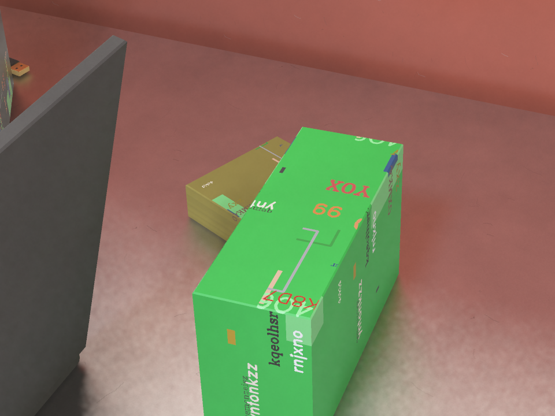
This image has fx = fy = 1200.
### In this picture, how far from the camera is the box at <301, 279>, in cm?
About 61.2 cm

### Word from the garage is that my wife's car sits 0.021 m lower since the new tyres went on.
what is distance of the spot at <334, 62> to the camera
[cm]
About 99.6 cm

